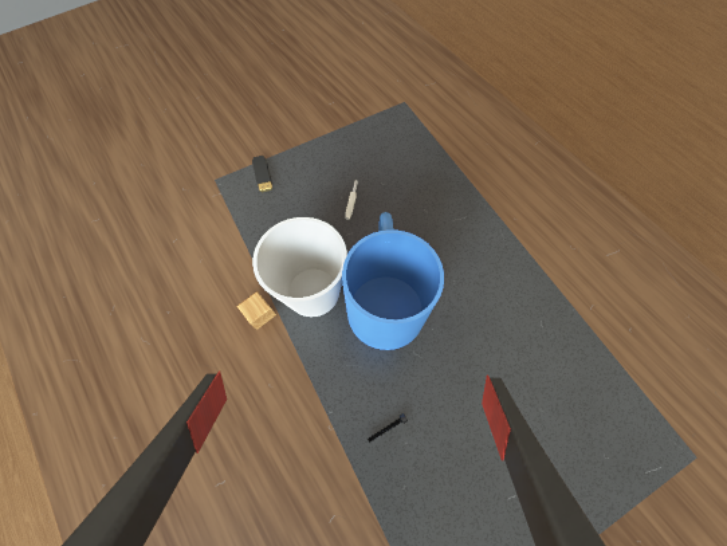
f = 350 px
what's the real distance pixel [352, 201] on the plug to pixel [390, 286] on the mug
107 millimeters
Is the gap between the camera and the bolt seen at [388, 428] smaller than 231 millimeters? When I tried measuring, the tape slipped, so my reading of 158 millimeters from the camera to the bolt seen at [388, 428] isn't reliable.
No
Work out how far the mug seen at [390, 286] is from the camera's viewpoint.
About 352 millimeters from the camera.
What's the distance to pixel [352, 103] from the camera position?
The depth is 462 millimeters.
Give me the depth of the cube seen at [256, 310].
I'd say 324 millimeters.
